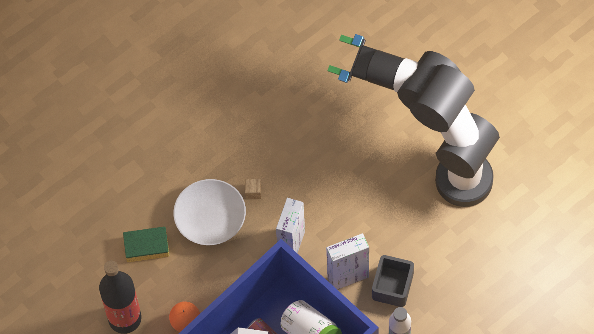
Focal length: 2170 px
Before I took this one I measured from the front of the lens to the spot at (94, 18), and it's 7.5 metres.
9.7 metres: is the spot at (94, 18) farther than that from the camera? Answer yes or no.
no
